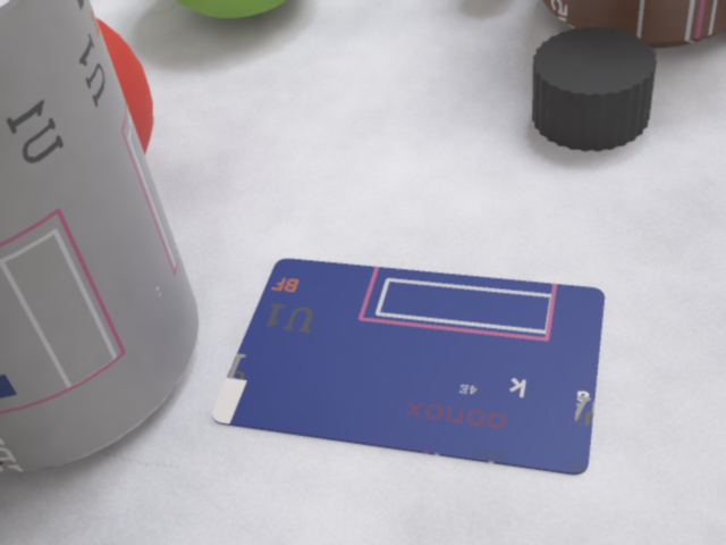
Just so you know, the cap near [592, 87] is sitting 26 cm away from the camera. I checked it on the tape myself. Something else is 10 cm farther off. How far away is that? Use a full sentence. Going by the figure you gave, it's 36 cm.
